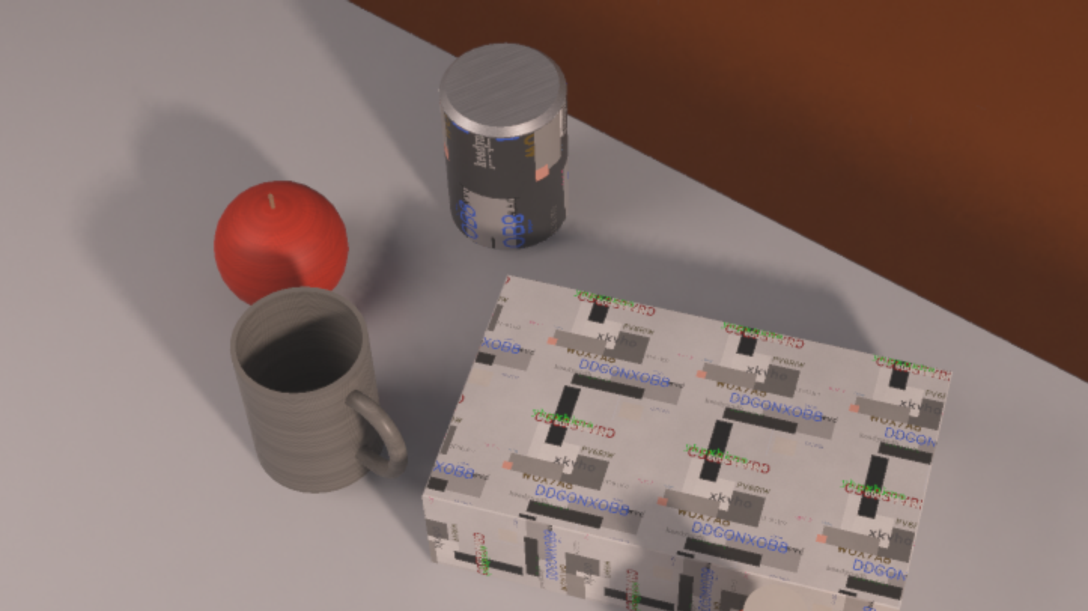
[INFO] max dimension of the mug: 11.6 cm
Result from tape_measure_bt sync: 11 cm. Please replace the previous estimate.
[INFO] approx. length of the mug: 11 cm
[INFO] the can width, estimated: 6.8 cm
